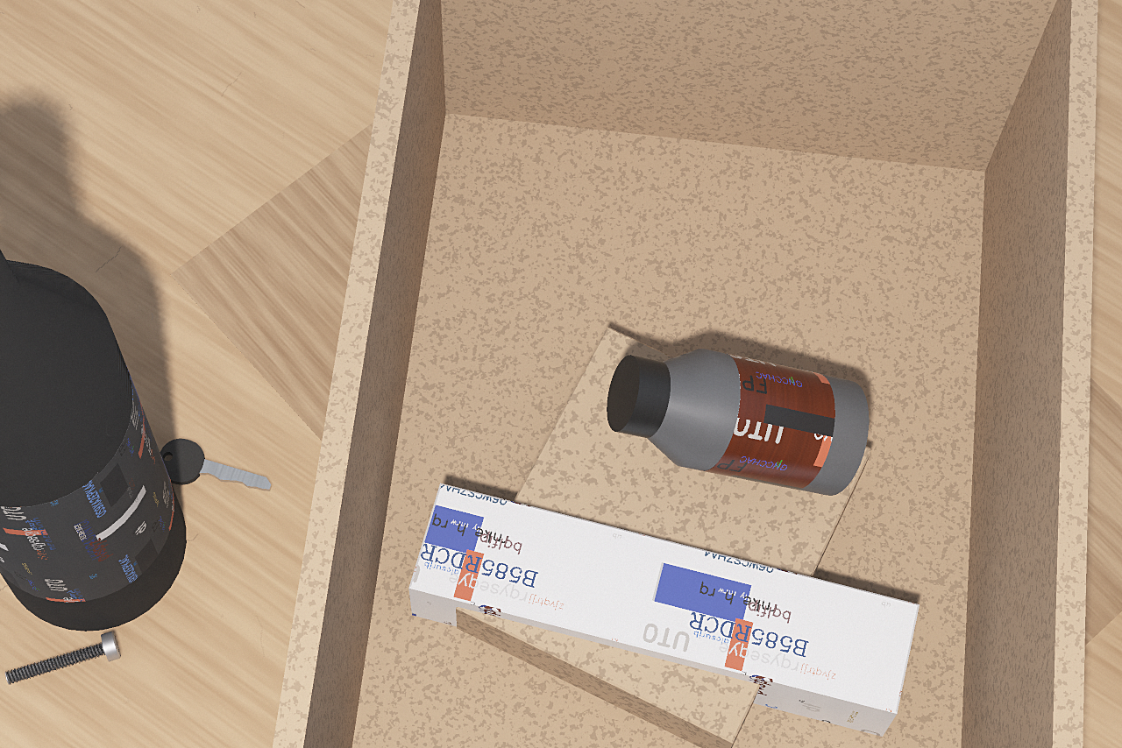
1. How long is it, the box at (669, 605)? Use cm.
19.4 cm.
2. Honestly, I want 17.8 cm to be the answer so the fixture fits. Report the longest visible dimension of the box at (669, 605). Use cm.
19.4 cm.
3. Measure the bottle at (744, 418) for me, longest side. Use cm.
10.2 cm.
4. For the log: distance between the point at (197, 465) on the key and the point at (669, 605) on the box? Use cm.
20.8 cm.
